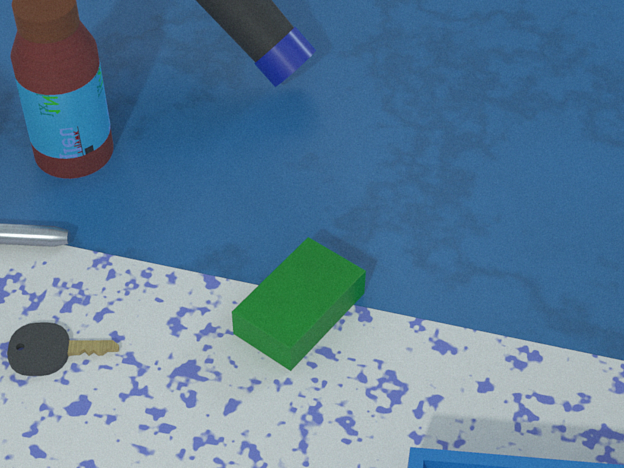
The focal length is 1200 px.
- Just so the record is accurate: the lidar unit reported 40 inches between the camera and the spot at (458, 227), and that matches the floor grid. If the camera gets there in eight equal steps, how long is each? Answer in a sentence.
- It works out to 5 inches.
